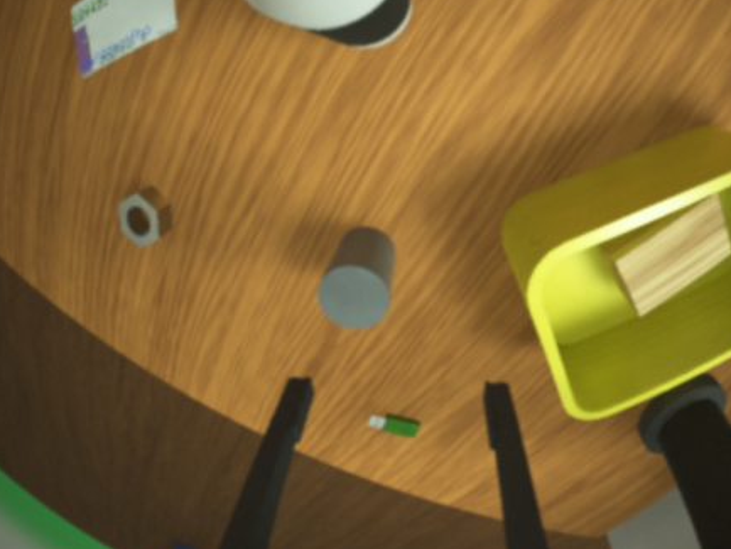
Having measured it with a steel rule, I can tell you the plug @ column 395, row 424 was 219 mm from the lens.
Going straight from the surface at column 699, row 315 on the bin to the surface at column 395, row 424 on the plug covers 176 mm.
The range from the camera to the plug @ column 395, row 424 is 219 mm.
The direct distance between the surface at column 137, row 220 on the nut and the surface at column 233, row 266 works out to 57 mm.
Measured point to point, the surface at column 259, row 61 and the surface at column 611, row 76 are 143 mm apart.
